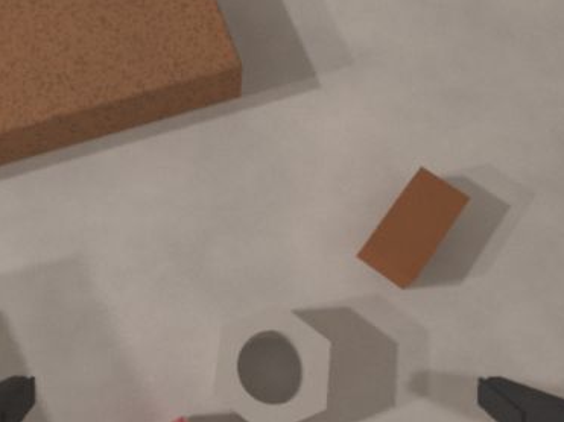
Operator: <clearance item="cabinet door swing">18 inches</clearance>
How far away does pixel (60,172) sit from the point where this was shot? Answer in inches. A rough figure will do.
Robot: Pixel (60,172) sits about 9 inches away.
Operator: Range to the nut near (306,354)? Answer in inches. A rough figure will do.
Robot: Depth: 8 inches.
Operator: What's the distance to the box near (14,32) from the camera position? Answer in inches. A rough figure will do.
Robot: About 9 inches.
